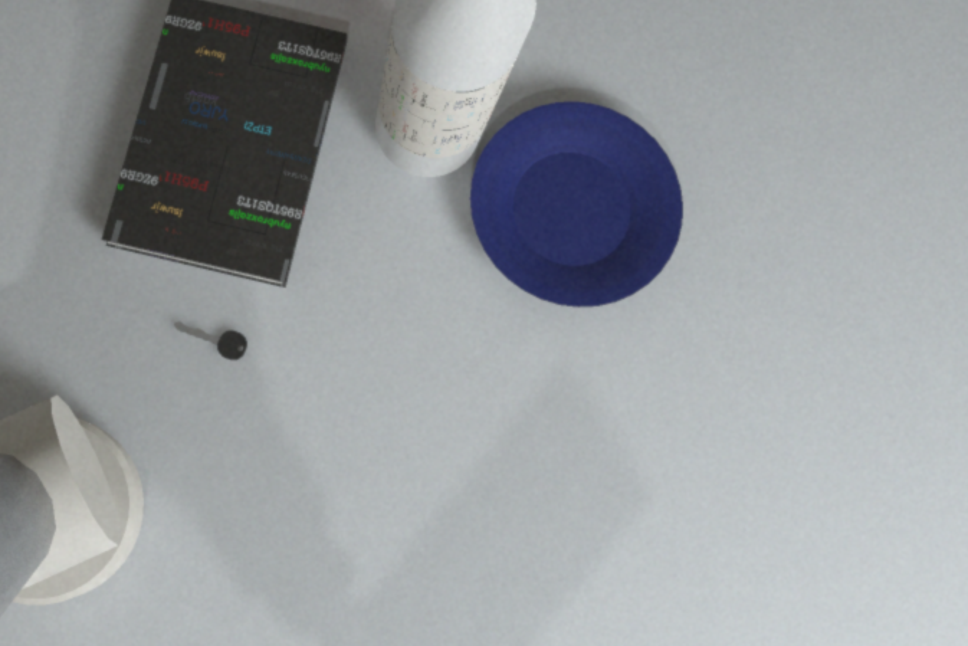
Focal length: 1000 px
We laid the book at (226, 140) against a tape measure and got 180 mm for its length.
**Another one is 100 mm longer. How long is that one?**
280 mm

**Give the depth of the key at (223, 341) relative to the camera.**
650 mm

